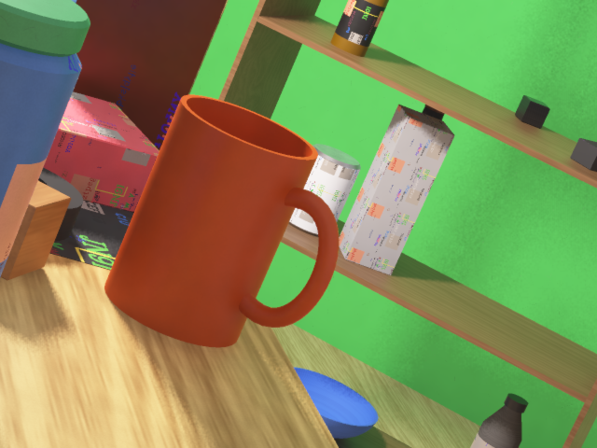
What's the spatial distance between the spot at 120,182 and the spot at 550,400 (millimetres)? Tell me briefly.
Close to 2557 mm.
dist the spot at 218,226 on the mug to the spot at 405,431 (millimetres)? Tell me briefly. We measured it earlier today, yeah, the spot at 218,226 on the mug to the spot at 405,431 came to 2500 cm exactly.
That 2500 cm doesn't fit this picture. I'd estimate 2514 mm.
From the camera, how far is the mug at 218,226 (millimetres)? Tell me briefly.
It's roughly 816 mm from the lens.
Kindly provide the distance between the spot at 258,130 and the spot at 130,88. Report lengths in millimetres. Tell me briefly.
I get 211 mm.
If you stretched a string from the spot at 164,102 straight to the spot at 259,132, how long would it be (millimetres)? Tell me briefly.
Looks like 203 mm.
